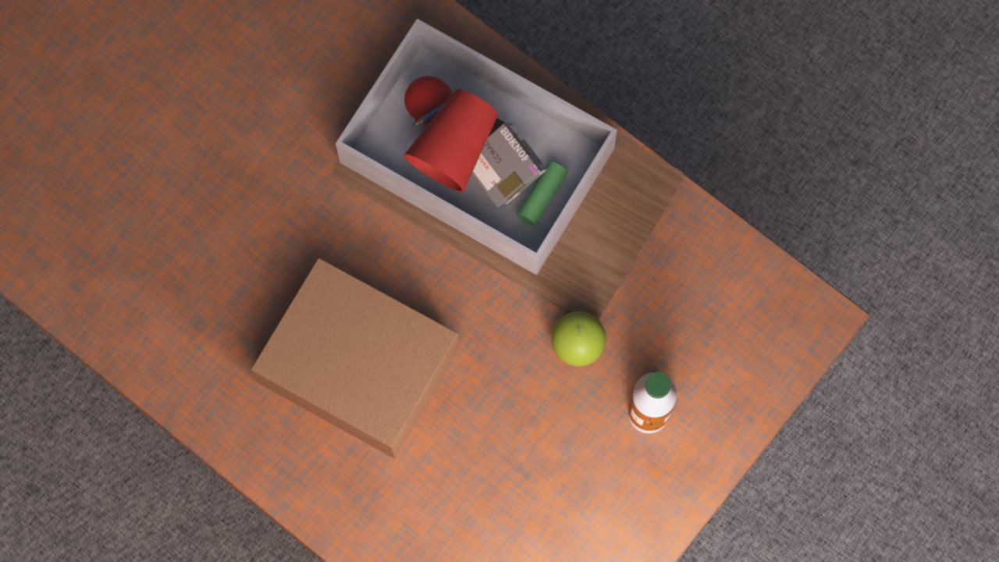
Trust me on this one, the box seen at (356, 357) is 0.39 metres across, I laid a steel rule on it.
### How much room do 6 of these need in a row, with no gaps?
2.34 metres

